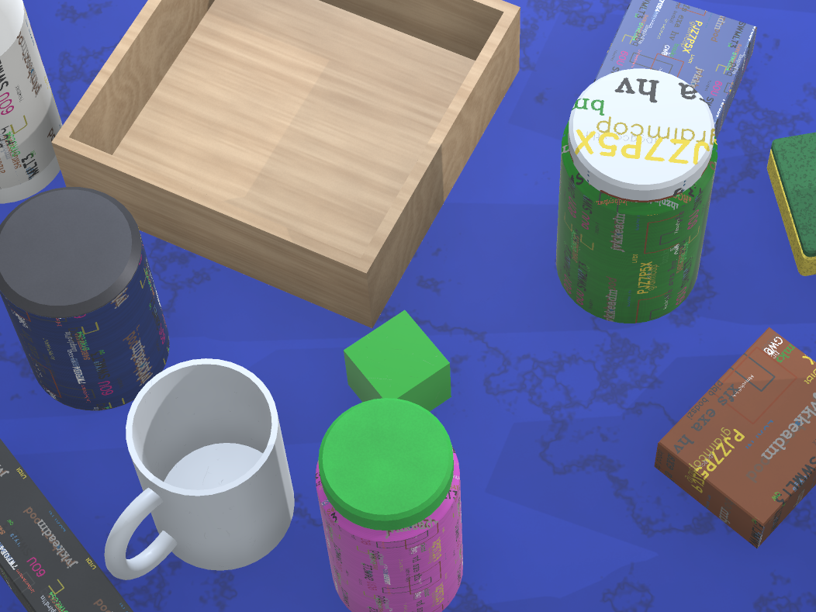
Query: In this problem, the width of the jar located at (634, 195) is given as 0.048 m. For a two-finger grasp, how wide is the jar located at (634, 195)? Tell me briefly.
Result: It's 0.048 m, as stated.
